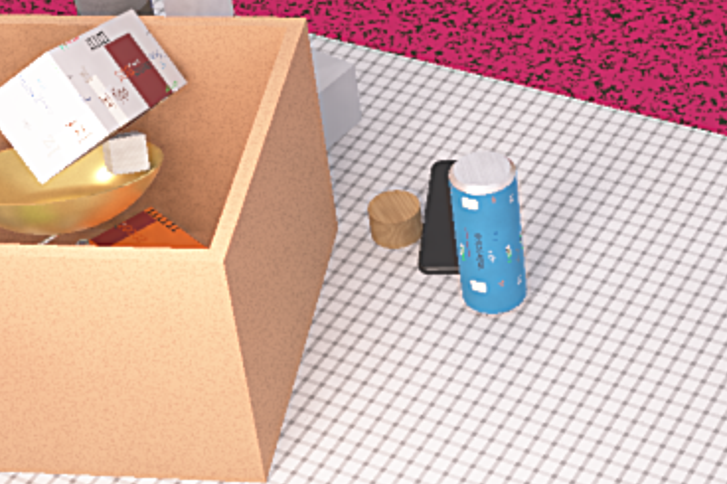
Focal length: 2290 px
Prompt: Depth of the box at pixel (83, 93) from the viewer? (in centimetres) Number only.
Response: 166

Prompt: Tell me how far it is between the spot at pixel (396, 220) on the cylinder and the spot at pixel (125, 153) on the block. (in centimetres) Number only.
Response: 24

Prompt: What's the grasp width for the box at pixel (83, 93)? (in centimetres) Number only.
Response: 8

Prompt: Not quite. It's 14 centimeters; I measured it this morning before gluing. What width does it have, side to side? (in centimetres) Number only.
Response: 14

